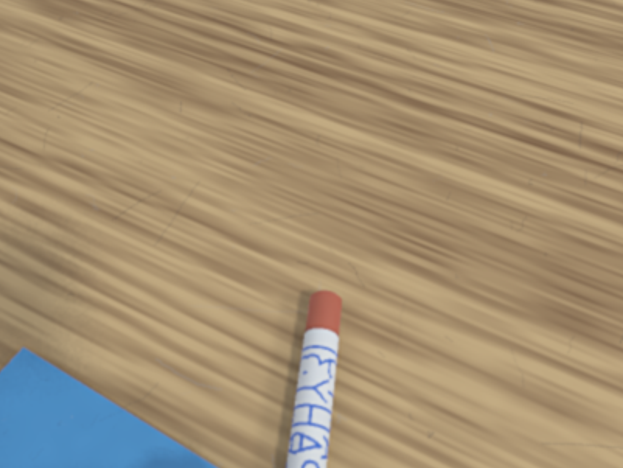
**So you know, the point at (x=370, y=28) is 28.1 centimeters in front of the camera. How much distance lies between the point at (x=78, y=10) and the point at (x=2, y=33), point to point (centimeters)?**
I get 3.8 centimeters.

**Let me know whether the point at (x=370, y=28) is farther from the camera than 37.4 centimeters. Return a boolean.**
false

